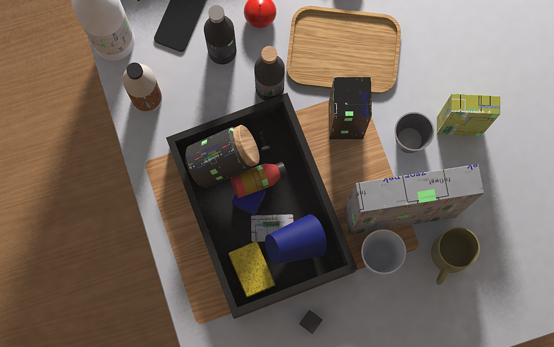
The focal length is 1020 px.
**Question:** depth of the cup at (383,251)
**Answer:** 2.06 m

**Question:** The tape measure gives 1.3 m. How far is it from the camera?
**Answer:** 1.3 m

